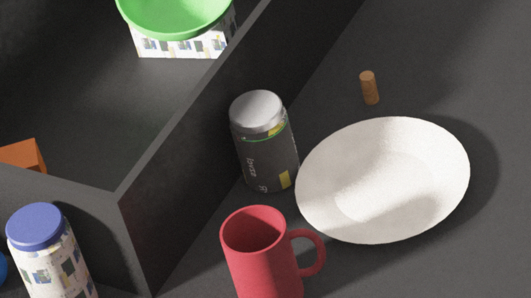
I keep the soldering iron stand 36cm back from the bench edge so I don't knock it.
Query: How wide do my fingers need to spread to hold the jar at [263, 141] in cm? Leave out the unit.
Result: 7
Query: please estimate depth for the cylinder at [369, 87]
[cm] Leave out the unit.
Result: 228
